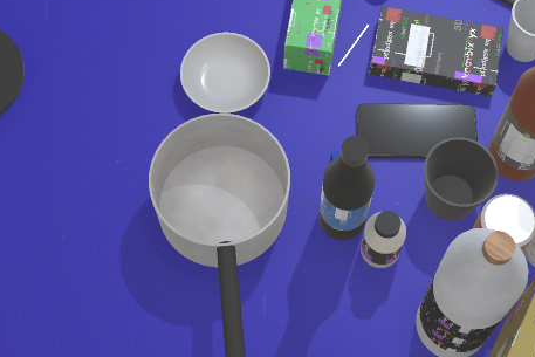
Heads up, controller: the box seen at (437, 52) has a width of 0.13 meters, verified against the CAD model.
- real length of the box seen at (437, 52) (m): 0.23
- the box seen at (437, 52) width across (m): 0.13
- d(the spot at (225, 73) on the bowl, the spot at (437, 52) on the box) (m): 0.39
